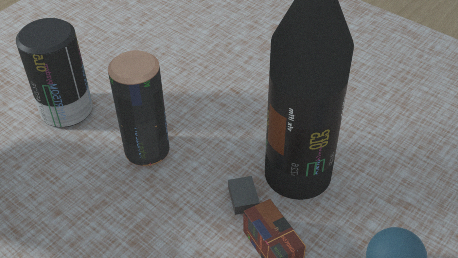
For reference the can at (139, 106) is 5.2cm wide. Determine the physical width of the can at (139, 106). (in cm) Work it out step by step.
True span: about 5.2 cm (as stated)
There's nothing to calculate: the width is 5.2 cm.
